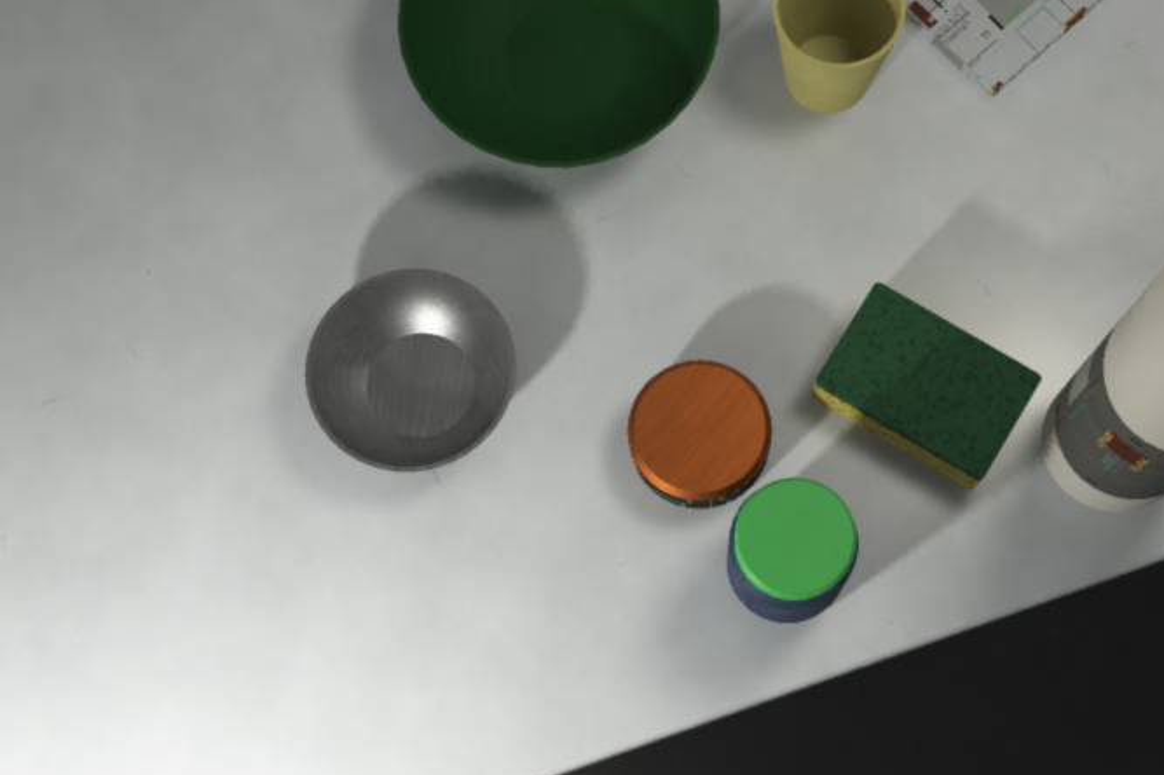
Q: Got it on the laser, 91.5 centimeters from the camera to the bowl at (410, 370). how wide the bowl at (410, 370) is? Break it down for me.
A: Depth ≈ 91.5 cm, as given
Edge pixels: (306, 370), (515, 370)
Span in the image = 515 − 306 = 209 px
Focal length ≈ 1610 px
True span = depth × span in the image / focal length = 91.5 × 209 / 1610 = 11.9 cm
